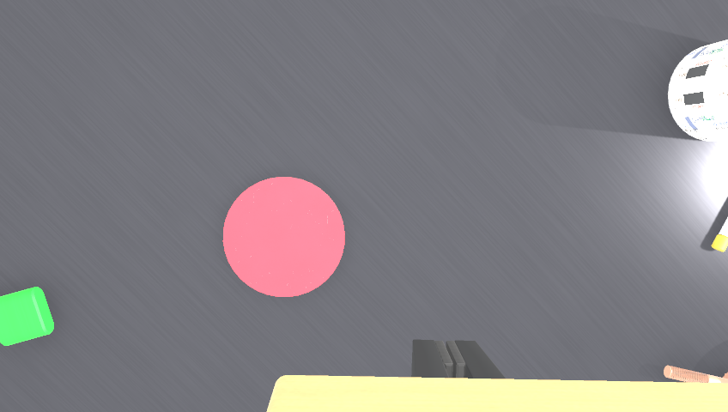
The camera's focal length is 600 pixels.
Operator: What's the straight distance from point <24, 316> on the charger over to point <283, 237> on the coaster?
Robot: 19.7 cm
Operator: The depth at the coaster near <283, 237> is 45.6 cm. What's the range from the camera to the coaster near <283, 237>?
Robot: 45.6 cm
